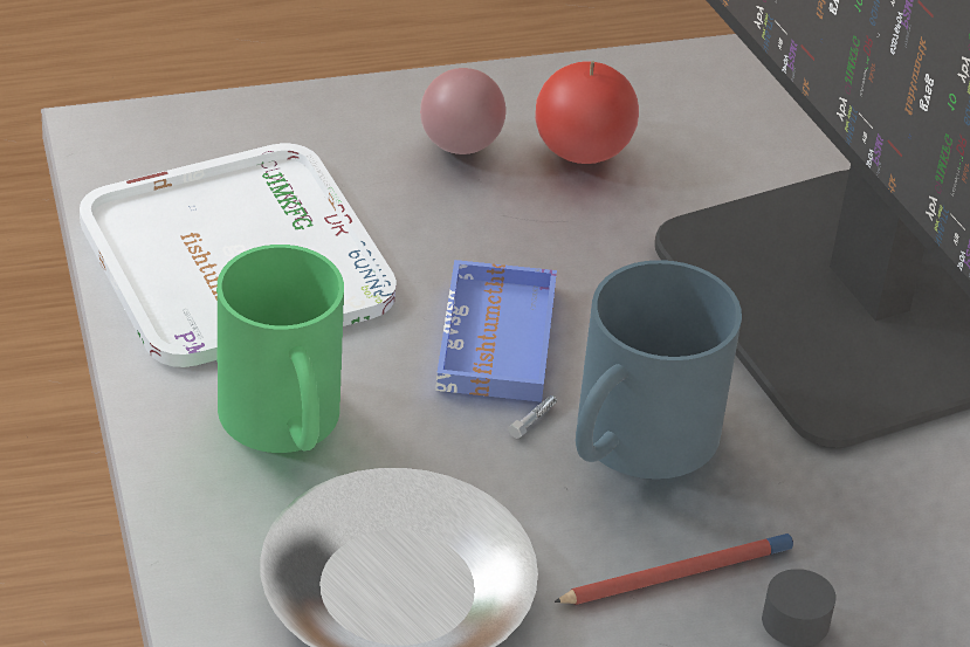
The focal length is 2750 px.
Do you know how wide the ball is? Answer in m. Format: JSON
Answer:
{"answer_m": 0.06}
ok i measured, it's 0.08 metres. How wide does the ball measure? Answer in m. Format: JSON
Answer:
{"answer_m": 0.08}
